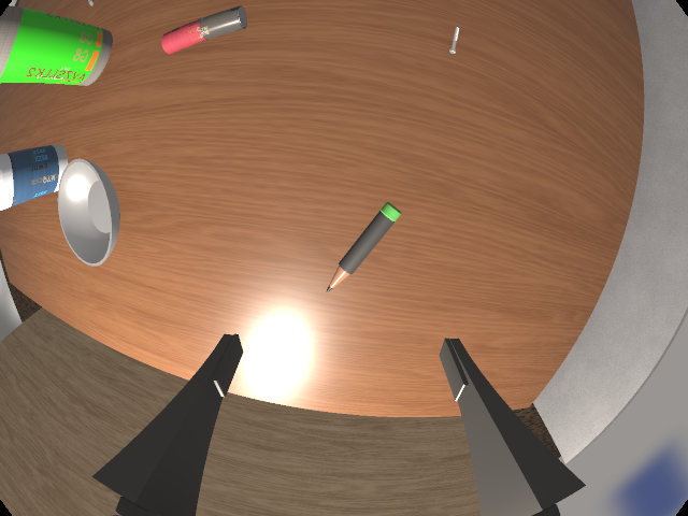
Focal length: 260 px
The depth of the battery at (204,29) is 12.2cm.
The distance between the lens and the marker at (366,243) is 19cm.
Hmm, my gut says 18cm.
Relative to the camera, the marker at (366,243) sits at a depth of 19cm.
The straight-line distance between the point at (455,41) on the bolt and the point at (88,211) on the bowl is 38.9cm.
